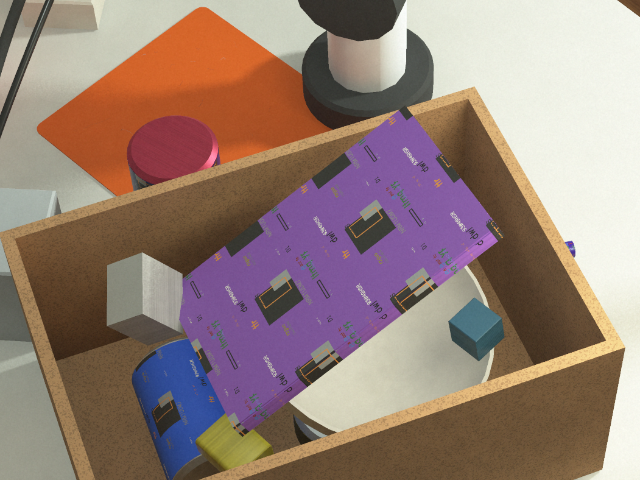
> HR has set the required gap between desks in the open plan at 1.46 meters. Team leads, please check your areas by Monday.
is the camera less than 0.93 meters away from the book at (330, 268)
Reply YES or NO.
NO
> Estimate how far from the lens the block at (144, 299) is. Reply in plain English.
Estimated at 1.24 meters.
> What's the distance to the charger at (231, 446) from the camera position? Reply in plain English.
Roughly 1.24 meters.
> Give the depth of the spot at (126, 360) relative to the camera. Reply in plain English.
Close to 1.4 meters.
